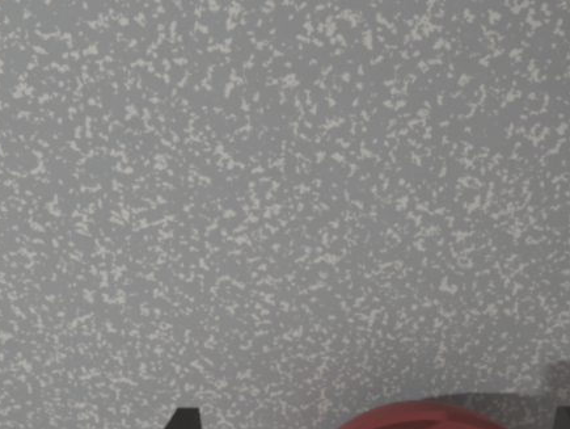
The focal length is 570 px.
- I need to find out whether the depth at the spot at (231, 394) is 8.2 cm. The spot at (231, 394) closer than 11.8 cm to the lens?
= No
